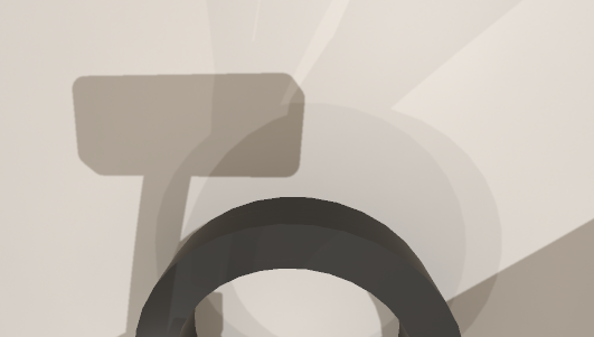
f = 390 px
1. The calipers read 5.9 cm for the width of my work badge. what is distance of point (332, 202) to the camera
Approx. 13 cm
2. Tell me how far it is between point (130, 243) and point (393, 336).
Approx. 10.2 cm
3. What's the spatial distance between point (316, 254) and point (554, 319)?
Approx. 9.2 cm
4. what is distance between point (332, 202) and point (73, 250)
Approx. 9.7 cm
